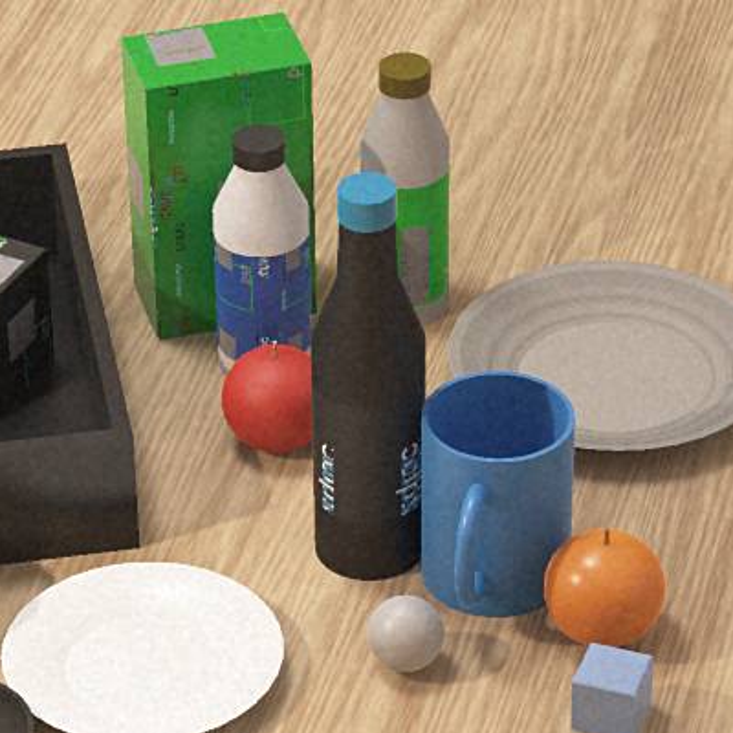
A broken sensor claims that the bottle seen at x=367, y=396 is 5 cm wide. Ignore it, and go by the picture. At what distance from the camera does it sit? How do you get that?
True span ≈ 5.8 cm
Endpoints: (312, 376), (424, 376)
Apparent span = 424 − 312 = 112 px
Focal length ≈ 3720 px
Distance from the camera = focal length × true span ÷ apparent span = 3720 × 5.8 ÷ 112 = 192.6 cm
